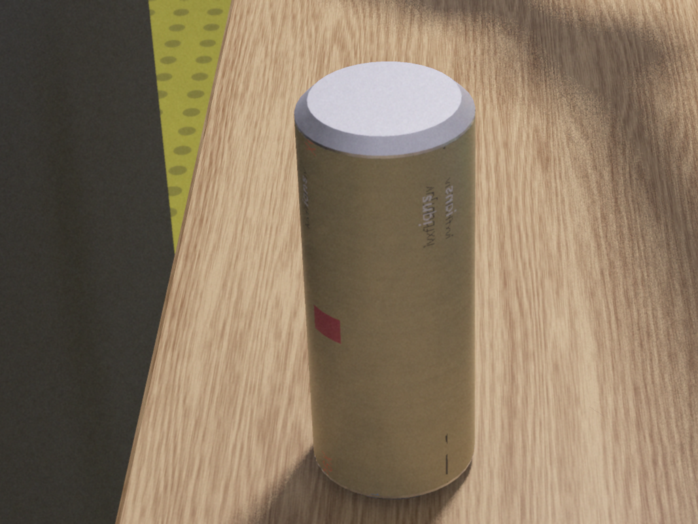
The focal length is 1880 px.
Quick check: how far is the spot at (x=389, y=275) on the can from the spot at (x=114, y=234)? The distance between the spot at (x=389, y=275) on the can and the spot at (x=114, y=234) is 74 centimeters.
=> 74 centimeters
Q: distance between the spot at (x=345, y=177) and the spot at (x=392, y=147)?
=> 1.7 centimeters
